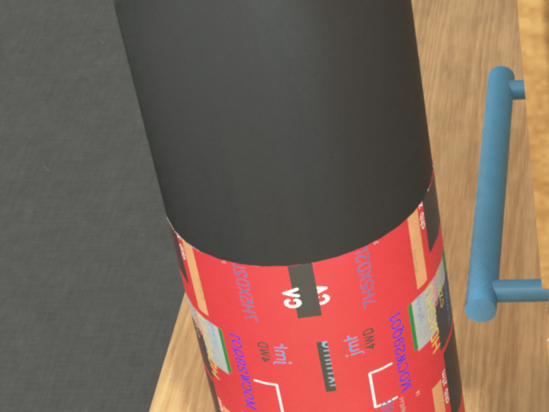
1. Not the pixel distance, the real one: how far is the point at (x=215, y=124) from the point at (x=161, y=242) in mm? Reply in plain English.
Close to 1703 mm.
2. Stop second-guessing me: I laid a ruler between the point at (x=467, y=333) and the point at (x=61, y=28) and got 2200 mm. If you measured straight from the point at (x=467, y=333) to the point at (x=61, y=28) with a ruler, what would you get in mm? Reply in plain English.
2200 mm
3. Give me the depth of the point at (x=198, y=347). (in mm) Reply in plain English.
The camera is 793 mm from the point at (x=198, y=347).
